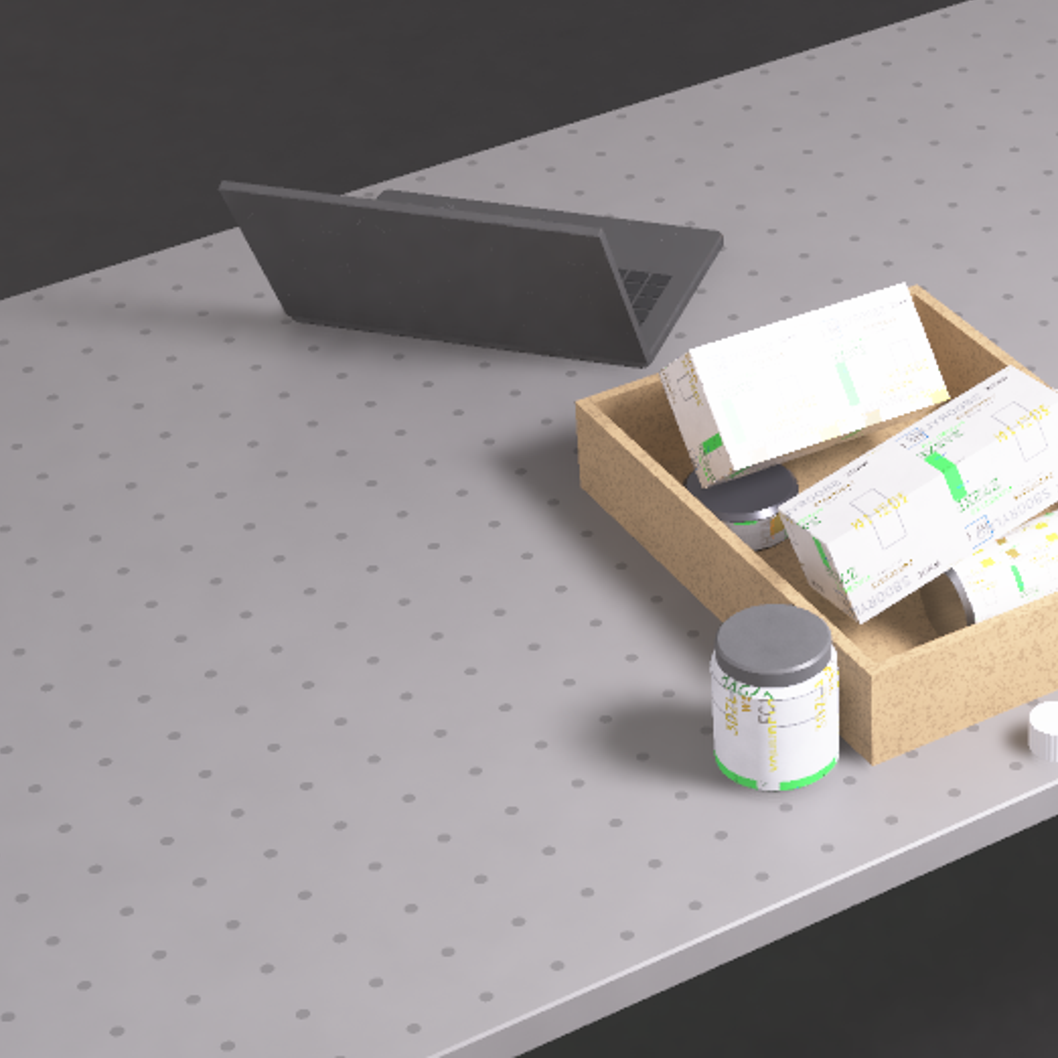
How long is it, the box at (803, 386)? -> 0.6 ft.
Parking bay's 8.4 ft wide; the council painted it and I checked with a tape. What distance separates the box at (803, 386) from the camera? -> 8.3 ft.
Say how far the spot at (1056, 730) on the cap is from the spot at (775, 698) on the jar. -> 0.6 ft.
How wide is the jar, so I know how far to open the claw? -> 0.3 ft.
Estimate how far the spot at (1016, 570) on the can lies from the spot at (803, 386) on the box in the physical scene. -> 0.7 ft.
